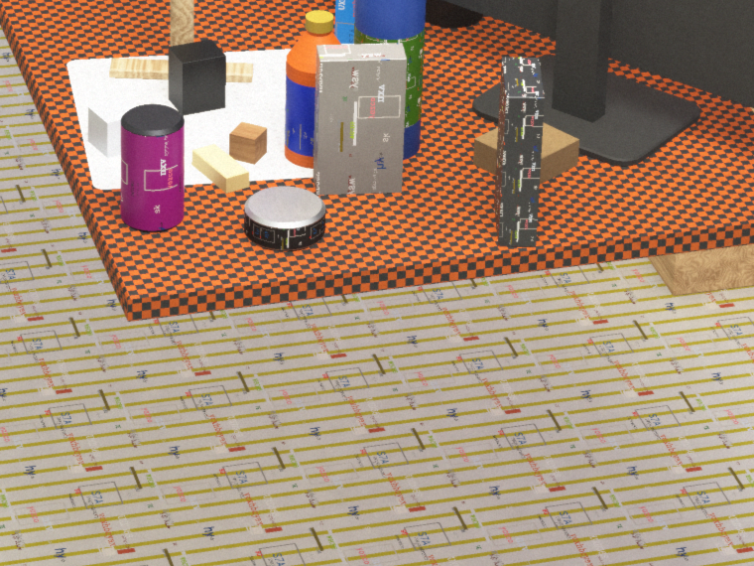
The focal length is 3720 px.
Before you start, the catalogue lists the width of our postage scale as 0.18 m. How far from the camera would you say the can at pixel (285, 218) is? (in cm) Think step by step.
Physical size ≈ 8.3 cm
Edges: (244, 218), (324, 218)
Size in pixels = 324 - 244 = 80 px
Depth = focal length * physical size / size in pixels = 3720 * 8.3 / 80 = 386.0 cm
